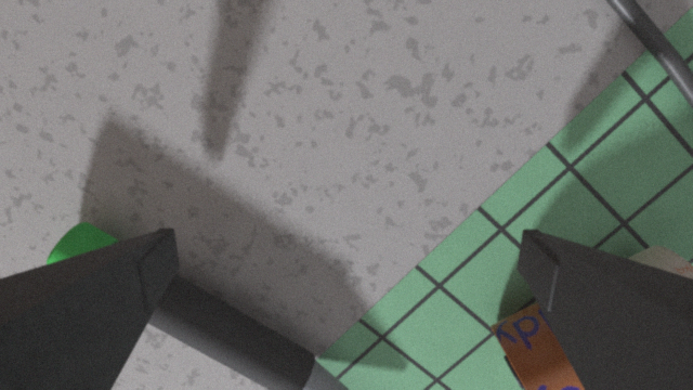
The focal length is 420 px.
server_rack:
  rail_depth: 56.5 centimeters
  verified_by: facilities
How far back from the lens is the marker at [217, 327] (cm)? About 13.9 centimeters.
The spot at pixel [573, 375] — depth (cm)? About 12.6 centimeters.
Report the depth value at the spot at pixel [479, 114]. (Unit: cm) About 13.3 centimeters.
